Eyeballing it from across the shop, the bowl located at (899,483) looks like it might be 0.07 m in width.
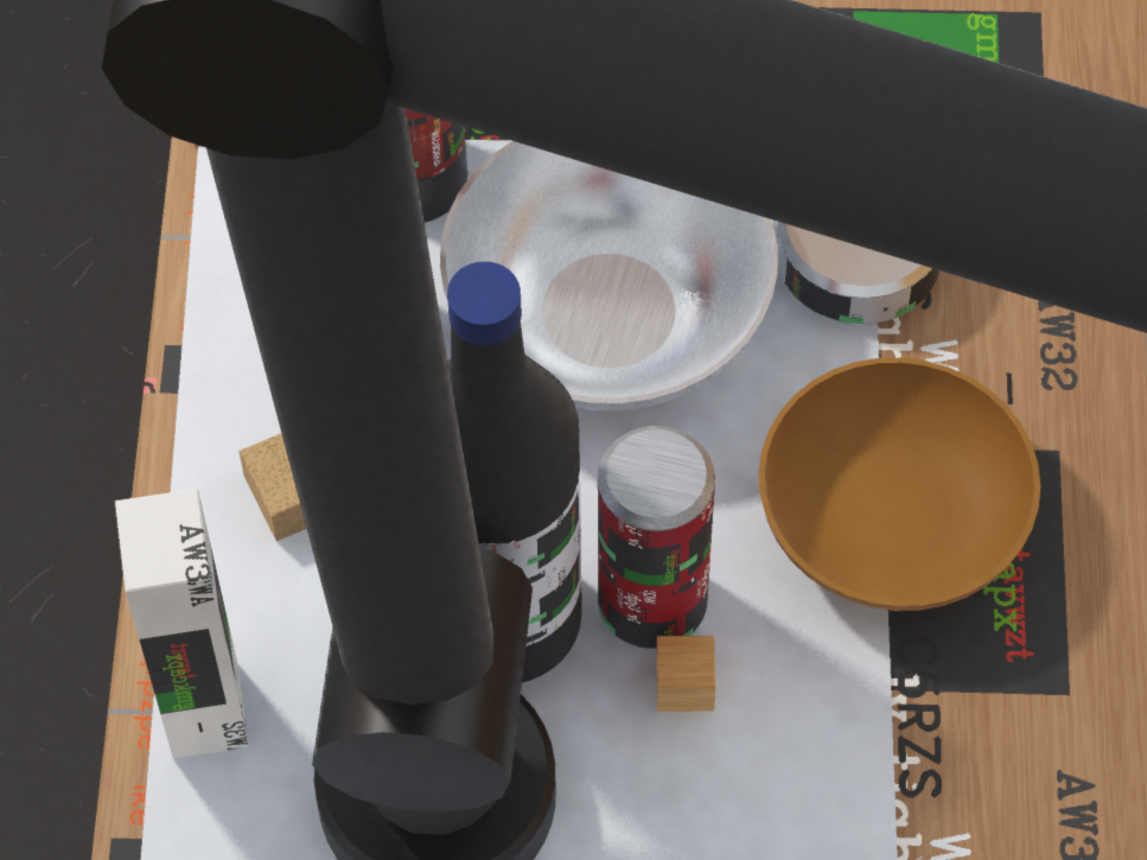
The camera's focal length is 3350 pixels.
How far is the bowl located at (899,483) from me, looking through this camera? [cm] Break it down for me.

Actual size ~ 13.5 cm
Edges: (759, 483), (1039, 483)
Apparent size = 1039 - 759 = 280 px
Distance = focal length * actual size / apparent size = 3350 * 13.5 / 280 = 161.5 cm
